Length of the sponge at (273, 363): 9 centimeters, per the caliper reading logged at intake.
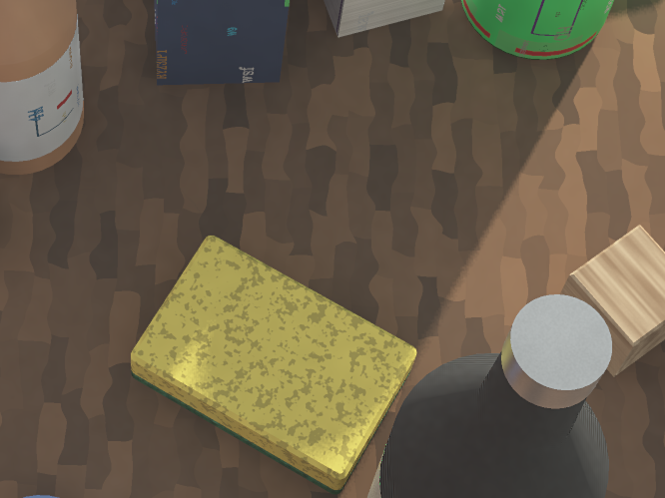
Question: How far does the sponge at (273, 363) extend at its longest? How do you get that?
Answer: Physical size = 9.0 cm (as stated)
No estimate is needed, so the answer is 9.0 cm.
